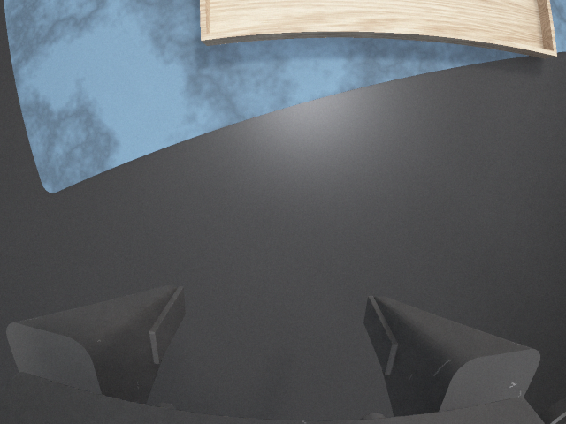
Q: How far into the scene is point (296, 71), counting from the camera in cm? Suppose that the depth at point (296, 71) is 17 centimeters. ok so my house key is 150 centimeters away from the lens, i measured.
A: 17 centimeters
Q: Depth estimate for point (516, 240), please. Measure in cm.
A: 19.4 centimeters
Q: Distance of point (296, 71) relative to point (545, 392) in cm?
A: 36.5 centimeters
